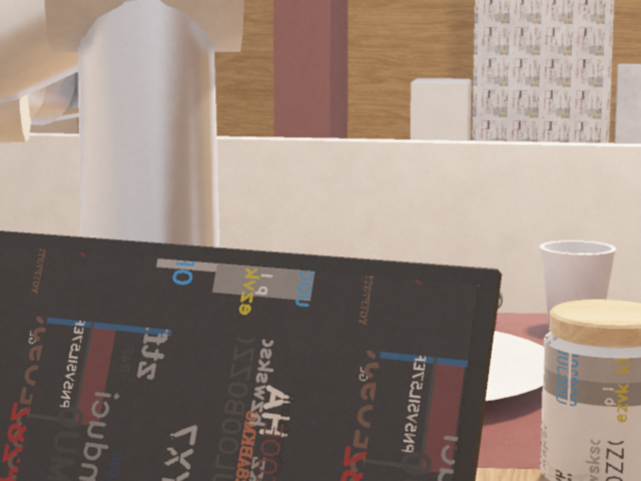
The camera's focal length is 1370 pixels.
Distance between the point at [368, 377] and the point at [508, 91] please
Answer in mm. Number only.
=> 2928
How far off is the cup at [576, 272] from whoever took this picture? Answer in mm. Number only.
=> 1287
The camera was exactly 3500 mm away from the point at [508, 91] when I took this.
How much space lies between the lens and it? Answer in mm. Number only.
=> 3500
